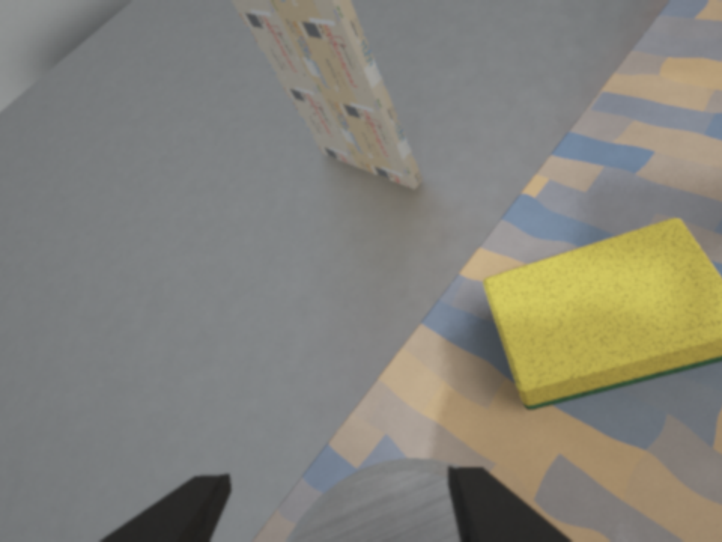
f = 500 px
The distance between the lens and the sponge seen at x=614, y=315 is 0.201 m.
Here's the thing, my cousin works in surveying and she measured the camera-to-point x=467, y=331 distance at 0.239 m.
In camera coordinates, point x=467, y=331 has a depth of 0.239 m.
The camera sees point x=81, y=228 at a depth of 2.17 m.
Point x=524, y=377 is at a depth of 0.19 m.
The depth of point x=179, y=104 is 2.469 m.
